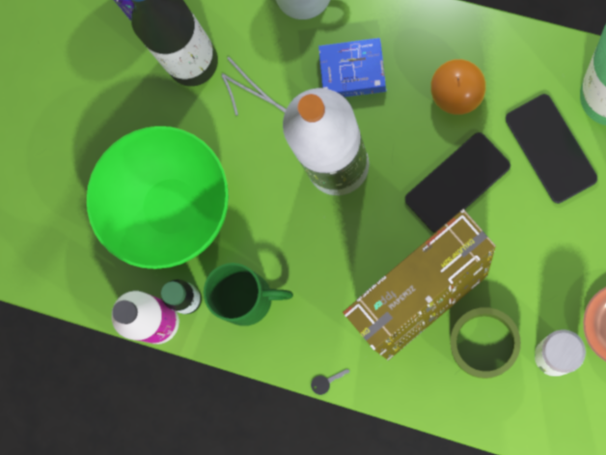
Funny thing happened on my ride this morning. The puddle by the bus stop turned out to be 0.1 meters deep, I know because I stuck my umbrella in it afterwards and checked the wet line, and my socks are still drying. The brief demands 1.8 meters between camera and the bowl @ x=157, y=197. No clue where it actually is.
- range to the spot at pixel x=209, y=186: 1.6 meters
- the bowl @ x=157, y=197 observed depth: 1.6 meters
